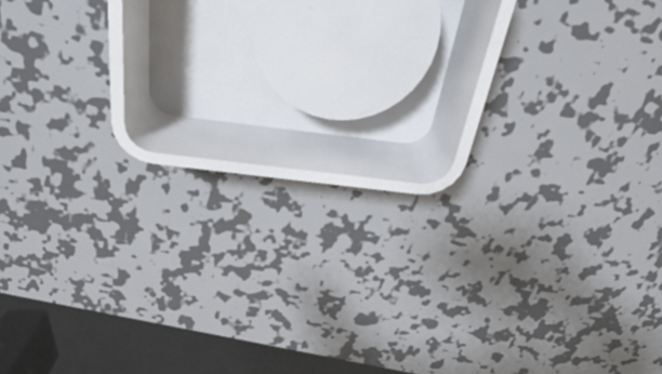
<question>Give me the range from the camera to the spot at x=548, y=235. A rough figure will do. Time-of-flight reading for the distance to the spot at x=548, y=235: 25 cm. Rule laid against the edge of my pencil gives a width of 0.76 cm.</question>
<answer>25 cm.</answer>
